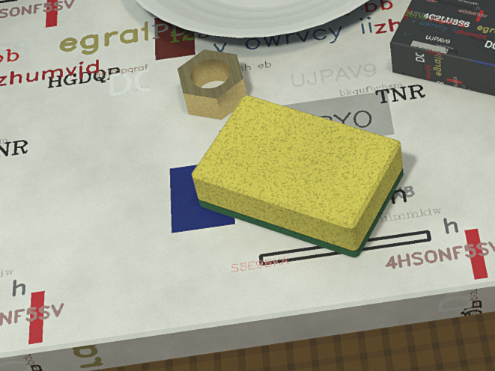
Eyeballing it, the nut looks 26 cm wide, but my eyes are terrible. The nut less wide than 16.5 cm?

Yep

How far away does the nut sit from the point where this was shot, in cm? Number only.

89.2

